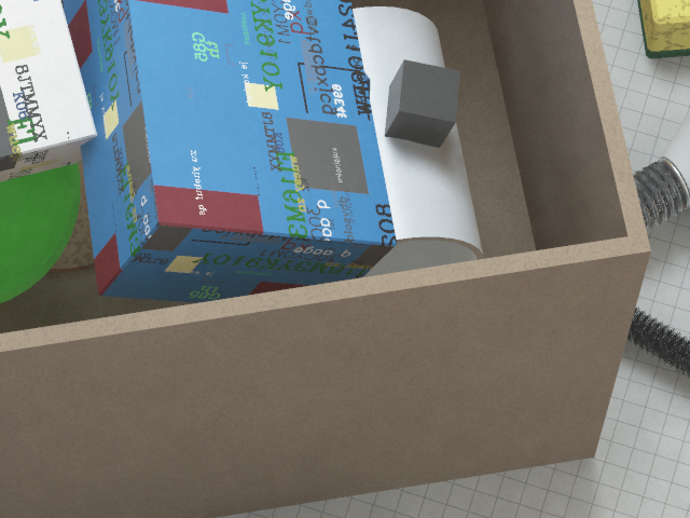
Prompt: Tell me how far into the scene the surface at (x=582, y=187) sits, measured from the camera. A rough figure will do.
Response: Estimated at 81 cm.

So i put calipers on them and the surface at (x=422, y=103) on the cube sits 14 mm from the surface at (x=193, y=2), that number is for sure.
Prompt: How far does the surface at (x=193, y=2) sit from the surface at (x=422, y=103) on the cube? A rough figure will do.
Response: It looks closer to 14 cm, so I'd double-check that 14 mm.

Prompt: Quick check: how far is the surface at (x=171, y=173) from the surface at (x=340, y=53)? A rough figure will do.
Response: Close to 10 cm.

